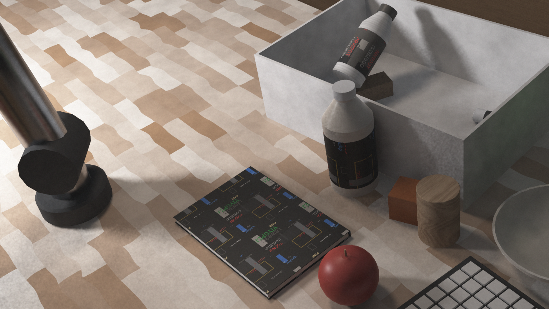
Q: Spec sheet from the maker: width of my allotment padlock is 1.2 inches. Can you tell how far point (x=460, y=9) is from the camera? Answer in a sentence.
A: Measured from the camera, point (x=460, y=9) is 110.4 inches away.
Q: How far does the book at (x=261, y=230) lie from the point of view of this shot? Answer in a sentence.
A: The depth at the book at (x=261, y=230) is 37.6 inches.
